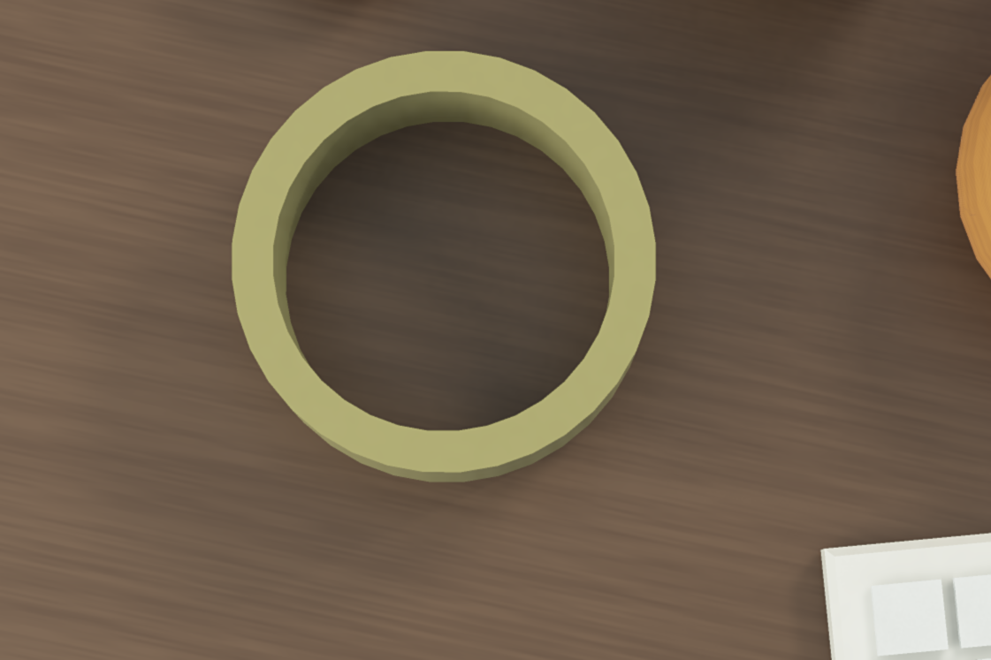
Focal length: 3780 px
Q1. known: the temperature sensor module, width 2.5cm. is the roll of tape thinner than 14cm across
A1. Yes

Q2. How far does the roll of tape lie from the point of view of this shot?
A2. 86cm

